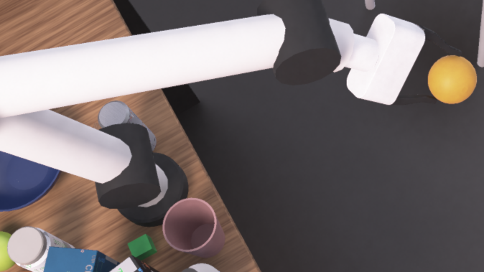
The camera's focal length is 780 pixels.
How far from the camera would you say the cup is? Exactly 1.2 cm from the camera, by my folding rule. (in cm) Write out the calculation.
1.2 cm can't be right, so I'll go by the picture.
True size ≈ 9.7 cm
Edge pixels: (164, 217), (224, 235)
Size in the image = sqrt((224 - 164)^2 + (235 - 217)^2) = 63 px
Depth = focal length * true size / size in the image = 780 * 9.7 / 63 = 120.1 cm
